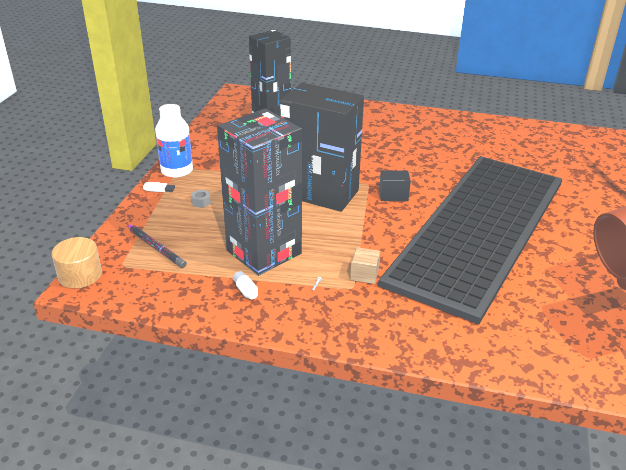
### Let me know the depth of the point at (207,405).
Approximately 159 cm.

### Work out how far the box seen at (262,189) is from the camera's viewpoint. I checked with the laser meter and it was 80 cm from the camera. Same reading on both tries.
80 cm.

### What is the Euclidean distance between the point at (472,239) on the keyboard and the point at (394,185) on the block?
Approximately 15 cm.

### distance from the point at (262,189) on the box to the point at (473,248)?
Approximately 29 cm.

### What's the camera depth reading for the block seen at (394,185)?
Approximately 99 cm.

